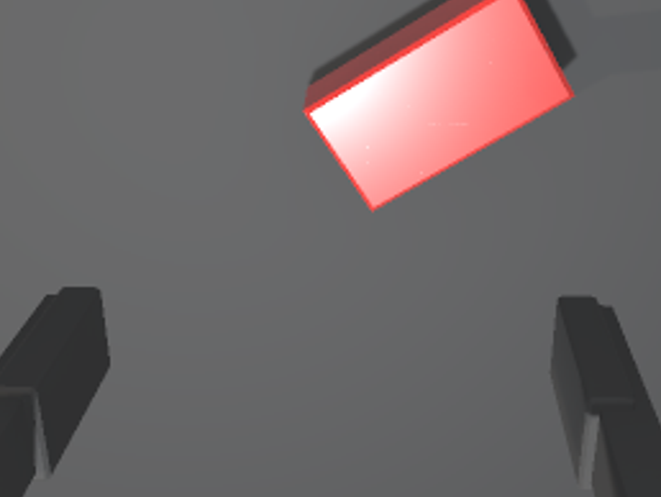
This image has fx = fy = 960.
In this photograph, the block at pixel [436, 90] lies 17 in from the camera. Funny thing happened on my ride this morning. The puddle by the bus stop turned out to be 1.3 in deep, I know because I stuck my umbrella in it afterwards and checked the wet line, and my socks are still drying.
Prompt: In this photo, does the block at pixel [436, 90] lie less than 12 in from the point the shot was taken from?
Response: No.

